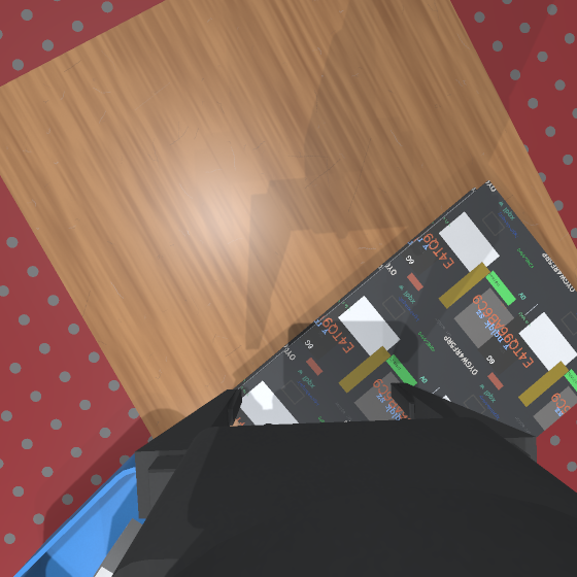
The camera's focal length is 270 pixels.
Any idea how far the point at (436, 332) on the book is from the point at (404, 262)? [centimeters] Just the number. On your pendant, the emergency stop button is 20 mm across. 4
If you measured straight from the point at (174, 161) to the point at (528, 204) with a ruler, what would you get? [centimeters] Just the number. 19.6
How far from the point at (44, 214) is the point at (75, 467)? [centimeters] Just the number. 13.7
